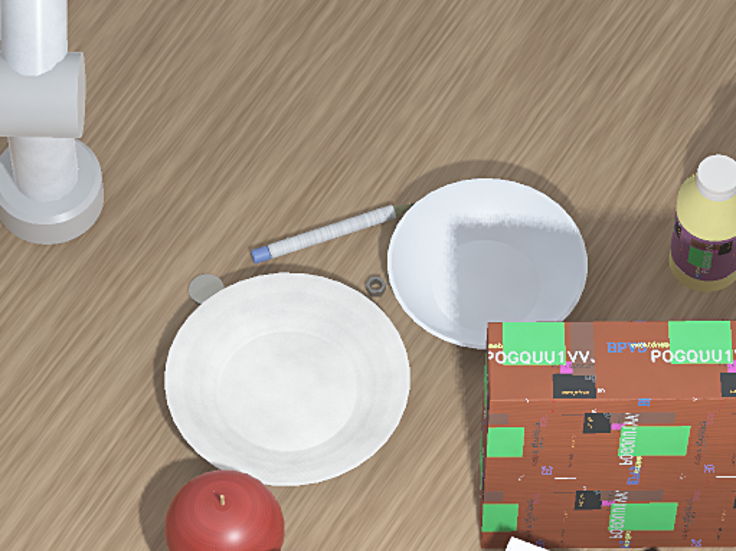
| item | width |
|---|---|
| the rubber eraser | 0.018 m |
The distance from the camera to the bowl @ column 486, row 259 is 2.5 m.
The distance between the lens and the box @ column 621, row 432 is 2.3 m.
